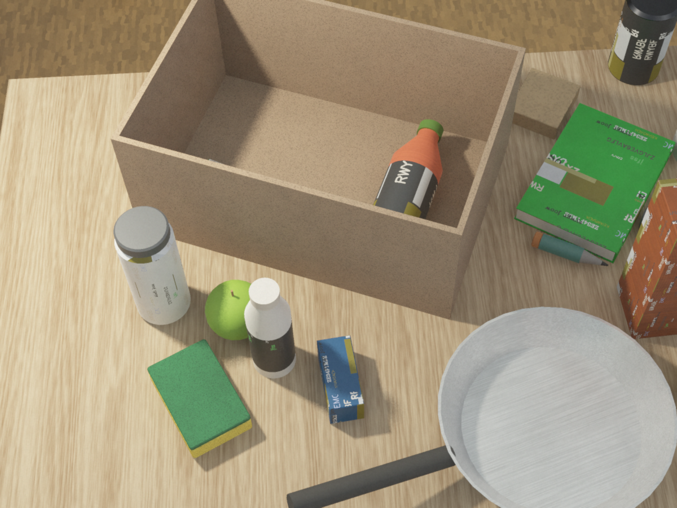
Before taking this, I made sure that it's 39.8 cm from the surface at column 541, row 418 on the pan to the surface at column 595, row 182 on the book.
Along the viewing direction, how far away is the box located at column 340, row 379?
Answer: 145.1 cm
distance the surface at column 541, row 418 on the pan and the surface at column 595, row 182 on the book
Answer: 39.8 cm
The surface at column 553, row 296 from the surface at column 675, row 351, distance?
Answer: 18.7 cm
